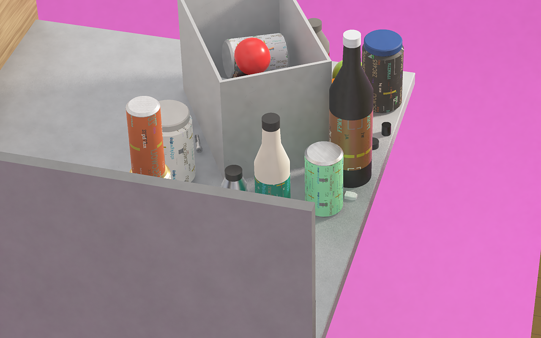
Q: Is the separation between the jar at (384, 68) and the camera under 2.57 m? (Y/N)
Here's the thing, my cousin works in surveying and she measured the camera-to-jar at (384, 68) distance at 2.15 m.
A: Y.
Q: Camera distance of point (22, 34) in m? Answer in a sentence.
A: The camera is 2.37 m from point (22, 34).
